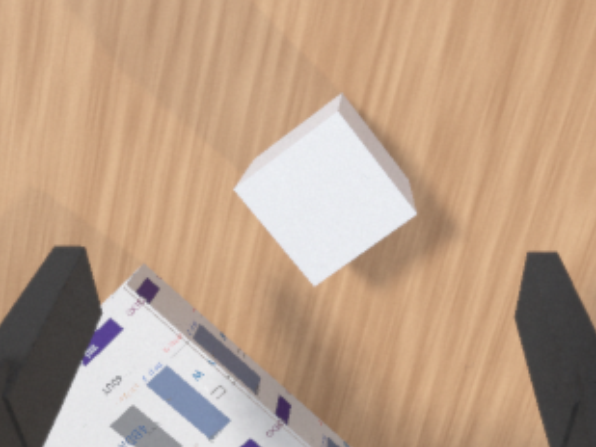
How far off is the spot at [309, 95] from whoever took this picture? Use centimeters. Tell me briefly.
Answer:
Approximately 22.4 centimeters.
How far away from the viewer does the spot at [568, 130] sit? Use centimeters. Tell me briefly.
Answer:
About 21.9 centimeters from the camera.
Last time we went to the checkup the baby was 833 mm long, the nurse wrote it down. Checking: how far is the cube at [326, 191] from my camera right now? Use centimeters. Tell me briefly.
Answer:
Somewhere near 19.5 centimeters.
